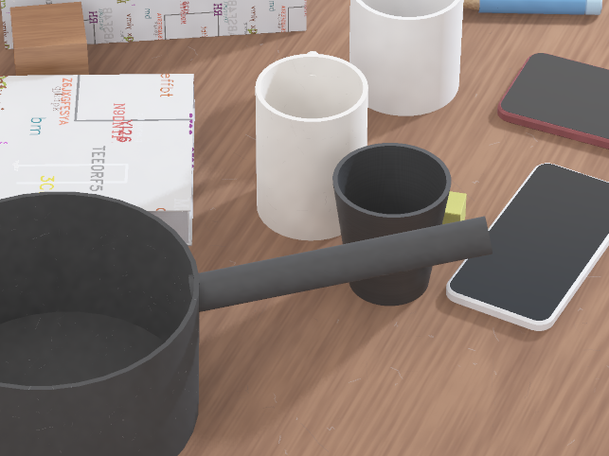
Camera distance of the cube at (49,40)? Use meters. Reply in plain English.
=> The distance from the camera to the cube at (49,40) is 1.7 m.
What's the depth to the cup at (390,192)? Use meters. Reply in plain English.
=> The cup at (390,192) is at a depth of 1.59 m.
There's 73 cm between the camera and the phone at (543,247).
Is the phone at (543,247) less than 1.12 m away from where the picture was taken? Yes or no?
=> Yes
